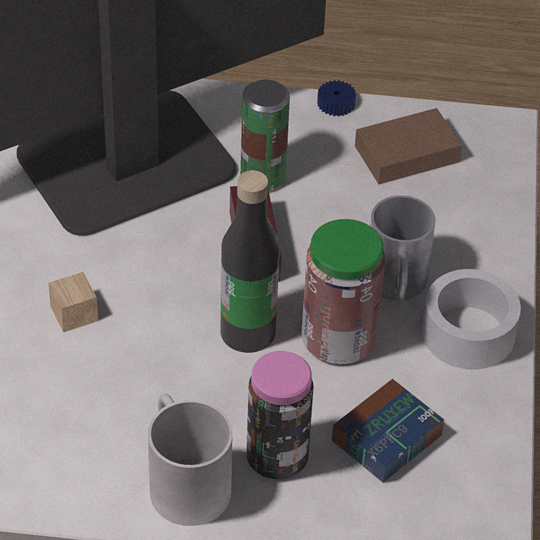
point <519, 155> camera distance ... 7.2 feet
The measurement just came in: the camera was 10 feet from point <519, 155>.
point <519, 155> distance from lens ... 10 feet
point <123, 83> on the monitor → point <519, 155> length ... 2.2 feet
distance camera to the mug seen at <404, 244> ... 9 feet
